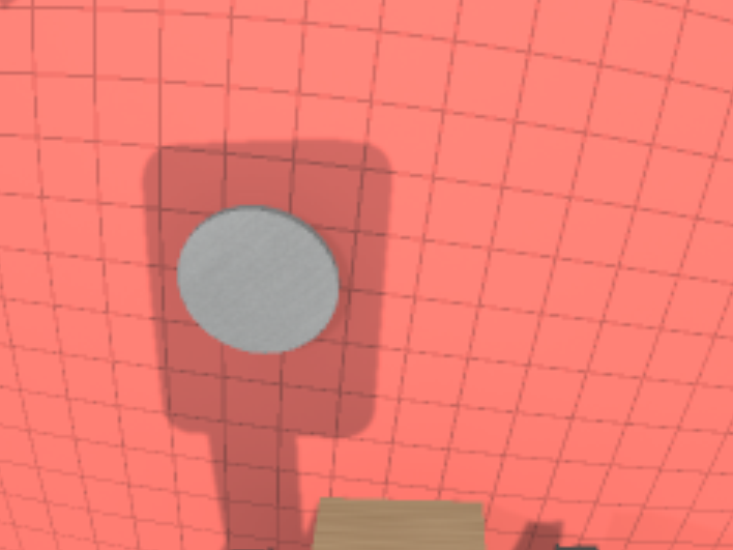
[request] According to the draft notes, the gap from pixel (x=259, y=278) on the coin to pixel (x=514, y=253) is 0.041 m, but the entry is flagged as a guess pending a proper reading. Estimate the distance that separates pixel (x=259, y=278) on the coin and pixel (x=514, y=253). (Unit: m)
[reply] Looks like 0.036 m.
